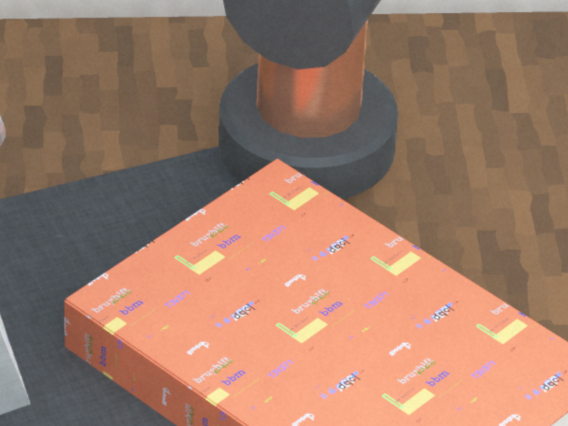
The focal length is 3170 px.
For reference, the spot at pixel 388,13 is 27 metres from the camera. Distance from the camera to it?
About 2.04 metres, going by the photo. Is 27 metres a typo?
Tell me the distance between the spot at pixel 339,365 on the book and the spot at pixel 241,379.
About 0.05 metres apart.
